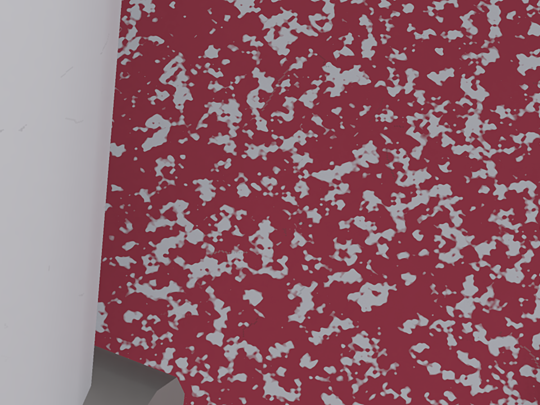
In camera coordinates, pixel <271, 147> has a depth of 1.057 m.
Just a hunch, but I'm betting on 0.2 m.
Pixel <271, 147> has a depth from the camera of 1.057 m.
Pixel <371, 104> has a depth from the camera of 1.066 m.
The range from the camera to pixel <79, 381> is 0.728 m.
